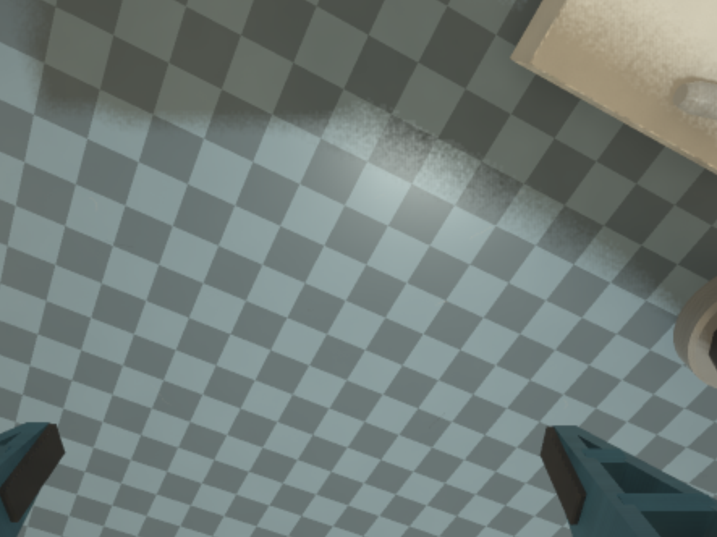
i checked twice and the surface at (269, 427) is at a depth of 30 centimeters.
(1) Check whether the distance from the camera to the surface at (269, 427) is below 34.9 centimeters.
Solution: yep
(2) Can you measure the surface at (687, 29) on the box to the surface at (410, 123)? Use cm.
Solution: 10.4
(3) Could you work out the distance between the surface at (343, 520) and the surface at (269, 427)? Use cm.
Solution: 9.3
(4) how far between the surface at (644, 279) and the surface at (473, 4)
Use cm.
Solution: 15.7
